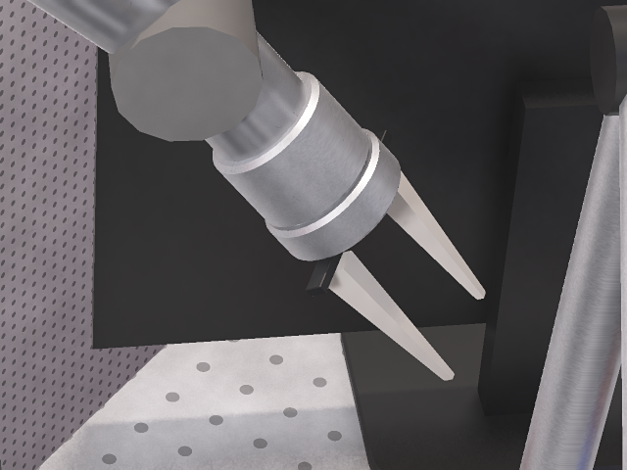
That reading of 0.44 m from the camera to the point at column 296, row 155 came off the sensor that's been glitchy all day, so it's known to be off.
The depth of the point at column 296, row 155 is 1.73 m.
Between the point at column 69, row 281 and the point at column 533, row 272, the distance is 0.64 m.
